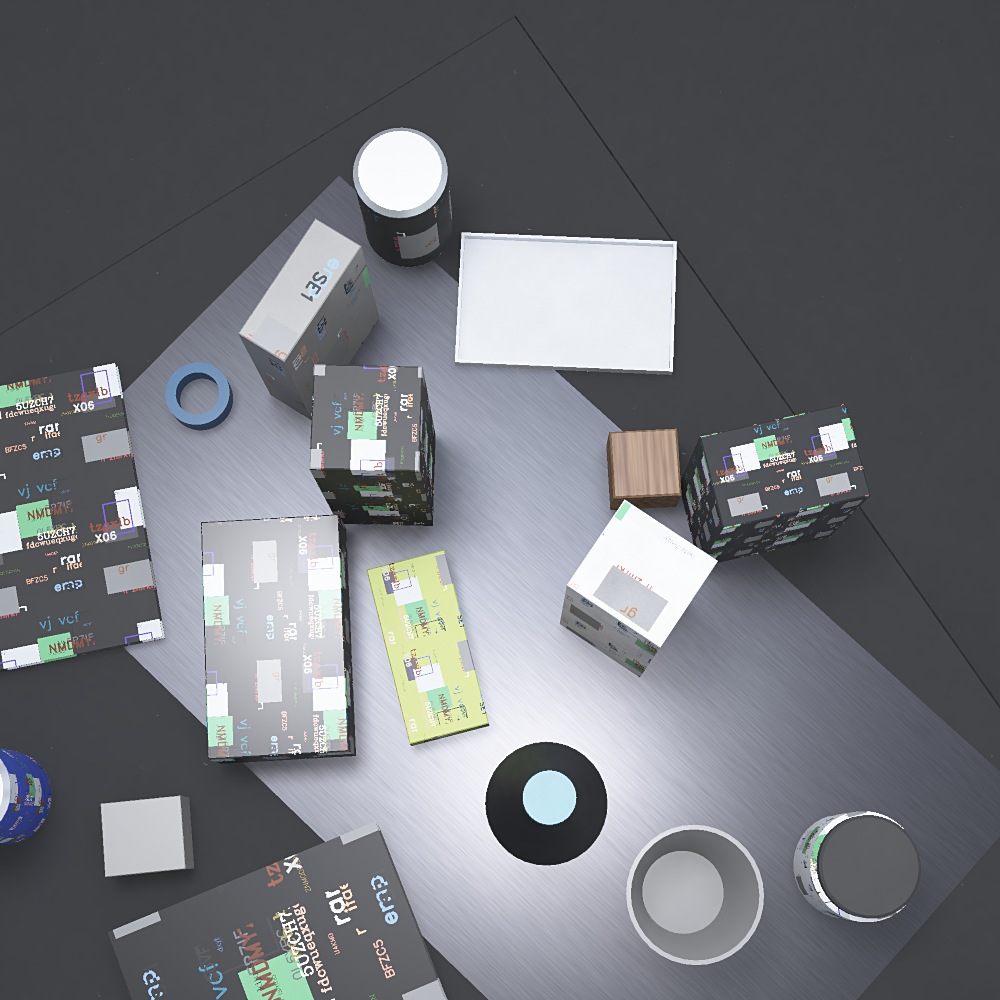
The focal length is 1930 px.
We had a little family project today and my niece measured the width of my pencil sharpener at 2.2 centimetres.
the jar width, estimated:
7 centimetres
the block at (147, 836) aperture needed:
6 centimetres
